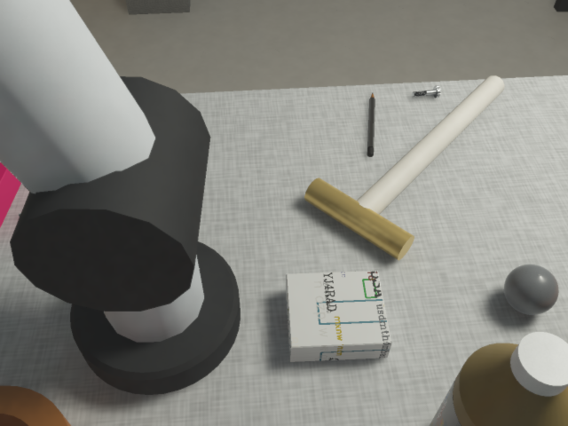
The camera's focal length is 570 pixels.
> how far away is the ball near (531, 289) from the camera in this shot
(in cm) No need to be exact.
46 cm
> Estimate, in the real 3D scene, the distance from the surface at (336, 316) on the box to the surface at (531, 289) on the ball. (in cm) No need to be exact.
16 cm
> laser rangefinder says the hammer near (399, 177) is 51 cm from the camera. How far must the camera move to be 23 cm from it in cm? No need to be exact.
28 cm
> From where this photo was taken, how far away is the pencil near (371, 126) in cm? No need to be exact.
58 cm
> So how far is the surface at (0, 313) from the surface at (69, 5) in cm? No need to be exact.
29 cm
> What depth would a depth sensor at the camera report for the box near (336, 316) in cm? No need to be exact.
42 cm
